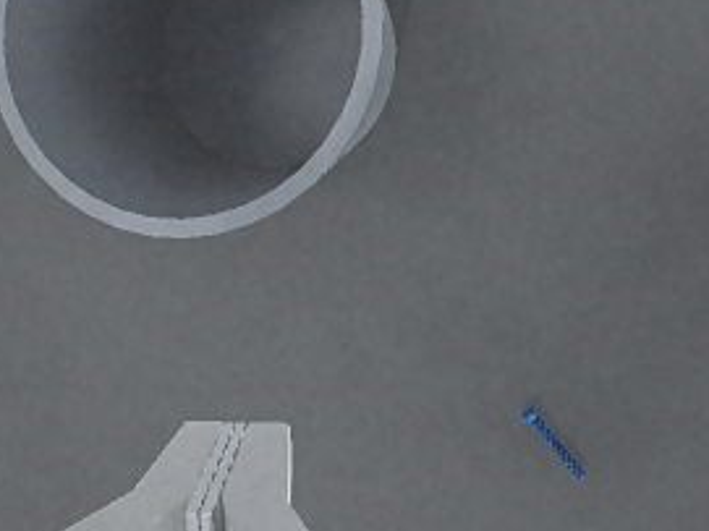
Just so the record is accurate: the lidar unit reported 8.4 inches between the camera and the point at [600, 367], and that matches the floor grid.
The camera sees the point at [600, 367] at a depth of 8.4 inches.
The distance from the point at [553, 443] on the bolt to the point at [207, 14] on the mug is 5.7 inches.
